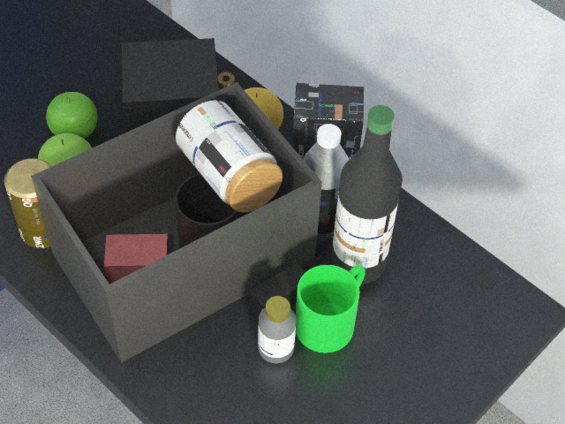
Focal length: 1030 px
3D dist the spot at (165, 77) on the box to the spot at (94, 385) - 3.4 ft
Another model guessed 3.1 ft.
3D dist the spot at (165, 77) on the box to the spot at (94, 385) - 3.4 ft
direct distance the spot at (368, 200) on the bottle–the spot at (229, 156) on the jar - 0.6 ft
